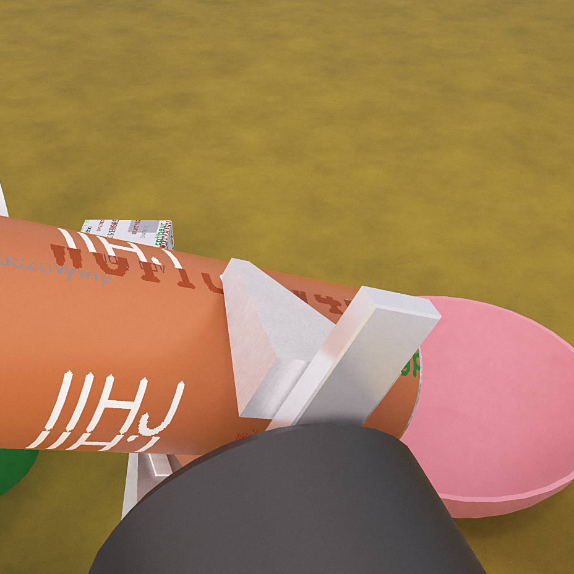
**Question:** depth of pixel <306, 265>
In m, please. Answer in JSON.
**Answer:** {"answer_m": 0.652}

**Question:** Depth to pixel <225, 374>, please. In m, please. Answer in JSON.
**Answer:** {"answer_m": 0.186}

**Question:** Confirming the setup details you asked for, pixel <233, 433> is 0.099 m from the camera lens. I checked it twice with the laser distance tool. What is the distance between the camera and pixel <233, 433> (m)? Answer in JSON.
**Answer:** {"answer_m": 0.099}

